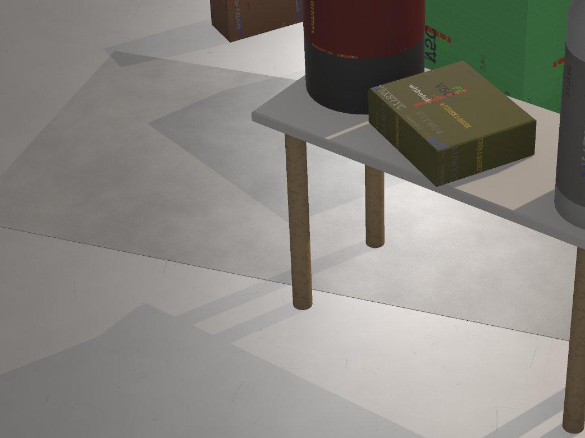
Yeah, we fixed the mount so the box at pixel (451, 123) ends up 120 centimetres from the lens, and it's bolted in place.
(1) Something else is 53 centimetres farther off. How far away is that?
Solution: It works out to 173 centimetres.
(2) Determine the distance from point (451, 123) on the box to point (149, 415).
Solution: It comes to 34 centimetres.
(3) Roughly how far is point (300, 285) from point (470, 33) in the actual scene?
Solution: It comes to 36.9 centimetres.
